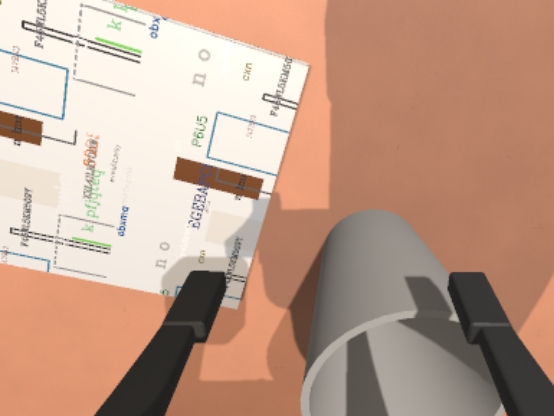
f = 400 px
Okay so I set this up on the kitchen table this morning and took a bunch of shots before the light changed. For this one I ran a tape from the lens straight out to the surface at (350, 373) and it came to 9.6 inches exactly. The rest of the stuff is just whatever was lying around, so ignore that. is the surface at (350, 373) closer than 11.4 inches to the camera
Yes.
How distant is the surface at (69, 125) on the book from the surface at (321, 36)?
Approx. 6 inches.
